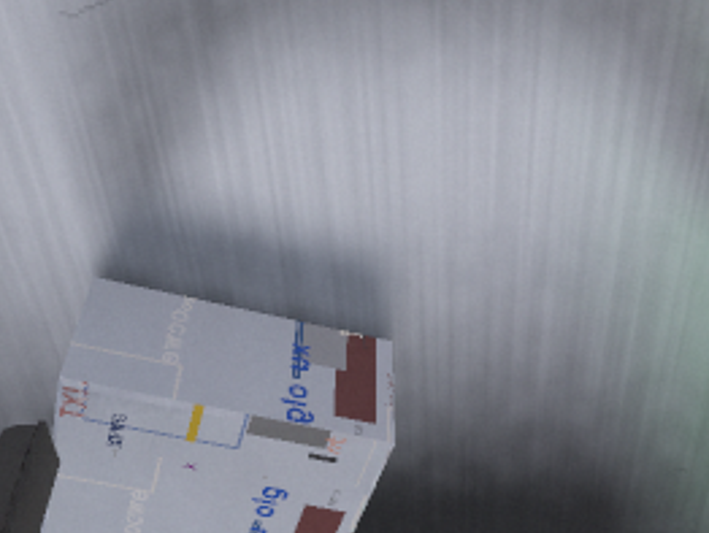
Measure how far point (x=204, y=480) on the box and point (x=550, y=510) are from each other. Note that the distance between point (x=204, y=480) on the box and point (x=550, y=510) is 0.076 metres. 0.076 metres
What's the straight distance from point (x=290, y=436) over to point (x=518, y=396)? ~0.047 metres
